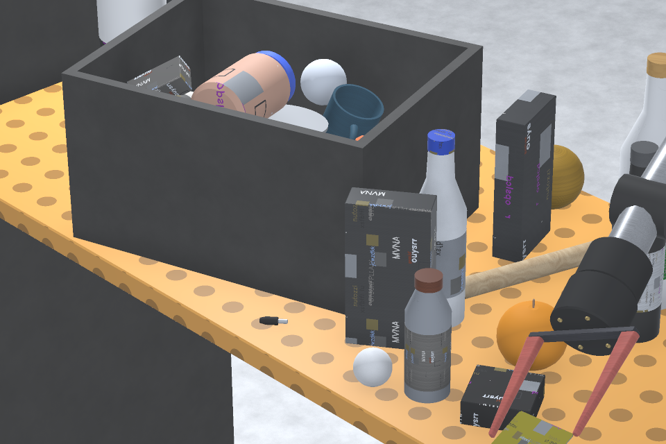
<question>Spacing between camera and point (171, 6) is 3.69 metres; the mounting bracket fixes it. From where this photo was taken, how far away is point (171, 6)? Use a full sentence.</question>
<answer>Relative to the camera, point (171, 6) sits at a depth of 3.69 metres.</answer>
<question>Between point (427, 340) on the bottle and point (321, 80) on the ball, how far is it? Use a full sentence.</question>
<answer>The vector from point (321, 80) on the ball to point (427, 340) on the bottle has a length of 0.62 metres.</answer>
